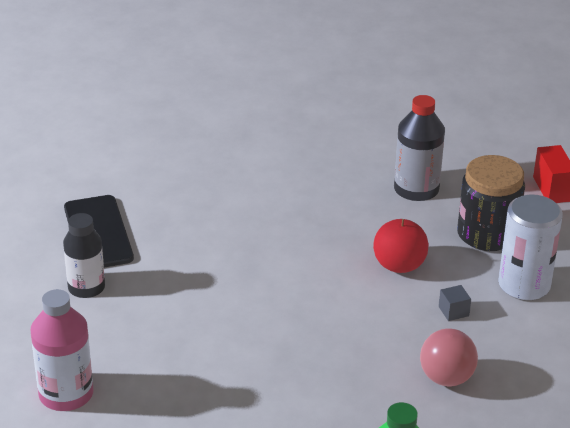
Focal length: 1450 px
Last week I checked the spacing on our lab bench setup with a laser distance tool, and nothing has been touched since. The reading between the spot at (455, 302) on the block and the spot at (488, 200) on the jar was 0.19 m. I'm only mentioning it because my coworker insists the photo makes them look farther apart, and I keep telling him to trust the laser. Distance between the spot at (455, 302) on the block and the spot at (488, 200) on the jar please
0.19 m
